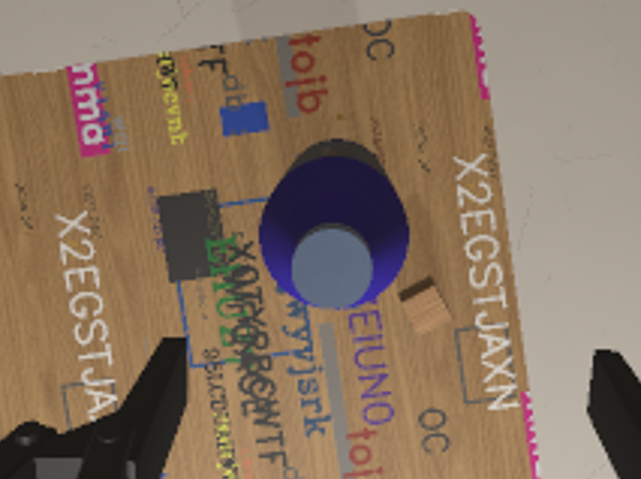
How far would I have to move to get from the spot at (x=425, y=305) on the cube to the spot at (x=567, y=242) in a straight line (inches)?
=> 4.1
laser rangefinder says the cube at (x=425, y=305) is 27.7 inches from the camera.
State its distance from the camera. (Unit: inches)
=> 27.7
